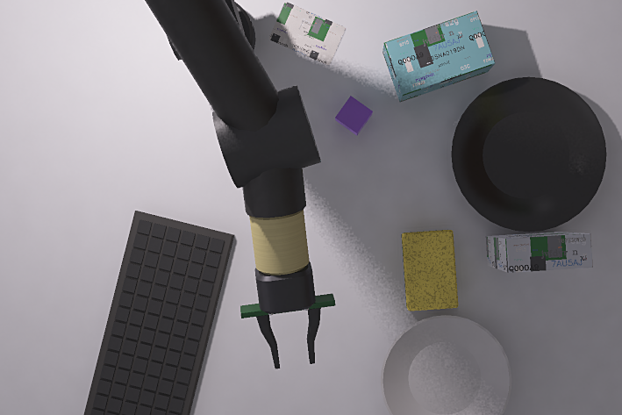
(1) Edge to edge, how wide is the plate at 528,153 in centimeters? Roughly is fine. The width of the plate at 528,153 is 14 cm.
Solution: 14 cm.
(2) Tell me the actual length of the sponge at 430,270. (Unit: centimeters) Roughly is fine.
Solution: ~7 cm.
